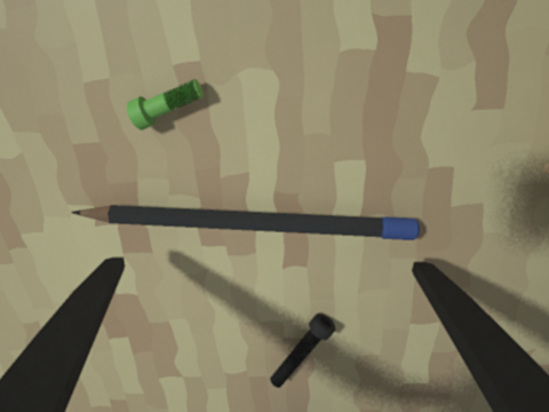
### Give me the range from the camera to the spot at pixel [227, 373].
17.2 cm.

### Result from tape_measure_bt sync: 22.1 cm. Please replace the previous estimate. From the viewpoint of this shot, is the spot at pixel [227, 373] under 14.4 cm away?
No.

